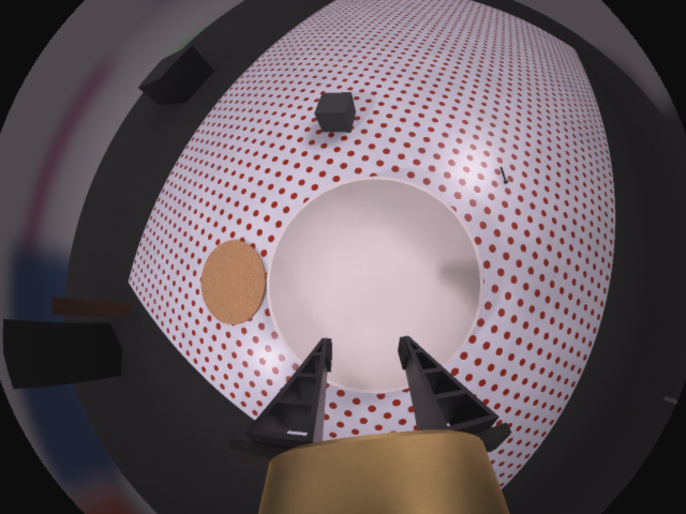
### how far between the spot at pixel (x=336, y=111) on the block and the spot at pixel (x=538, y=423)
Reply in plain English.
It comes to 44.6 centimeters.

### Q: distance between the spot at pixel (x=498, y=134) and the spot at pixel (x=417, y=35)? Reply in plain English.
I'd say 27.4 centimeters.

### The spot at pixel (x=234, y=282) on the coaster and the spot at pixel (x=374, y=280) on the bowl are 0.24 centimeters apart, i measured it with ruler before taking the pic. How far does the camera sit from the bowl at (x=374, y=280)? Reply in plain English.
21.4 centimeters, roughly.

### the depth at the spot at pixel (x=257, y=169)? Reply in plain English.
Looks like 26.8 centimeters.

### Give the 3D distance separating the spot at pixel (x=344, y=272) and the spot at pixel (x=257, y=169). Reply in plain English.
Looks like 17.9 centimeters.

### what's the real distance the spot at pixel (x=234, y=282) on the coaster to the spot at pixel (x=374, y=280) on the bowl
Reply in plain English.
0.24 centimeters can't be right. It looks like about 16.1 centimeters.

